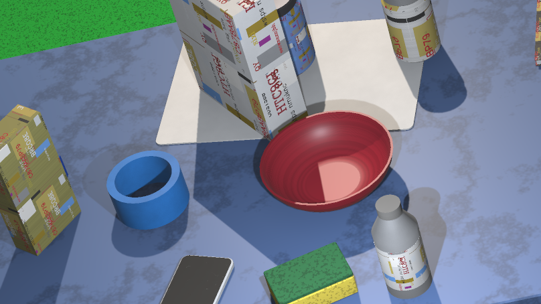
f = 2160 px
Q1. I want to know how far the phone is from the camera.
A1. Around 265 centimetres

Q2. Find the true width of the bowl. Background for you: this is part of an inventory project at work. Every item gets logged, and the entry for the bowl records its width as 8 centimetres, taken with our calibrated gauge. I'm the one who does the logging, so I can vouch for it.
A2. 8 centimetres

